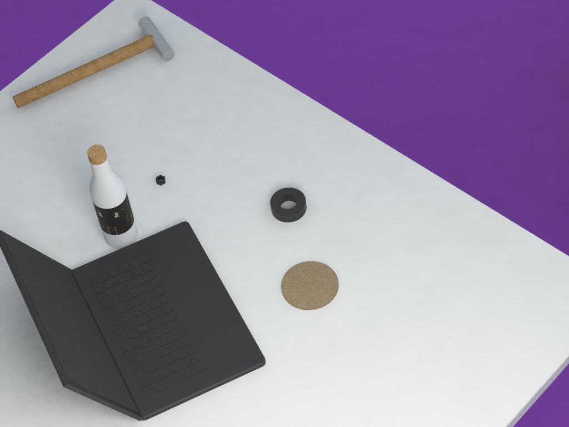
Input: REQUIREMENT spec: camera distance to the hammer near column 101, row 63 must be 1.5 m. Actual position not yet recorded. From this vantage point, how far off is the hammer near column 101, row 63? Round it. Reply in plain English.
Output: Somewhere near 2.8 m.
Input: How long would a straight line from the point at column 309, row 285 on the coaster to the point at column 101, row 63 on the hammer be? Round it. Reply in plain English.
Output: roughly 0.7 m
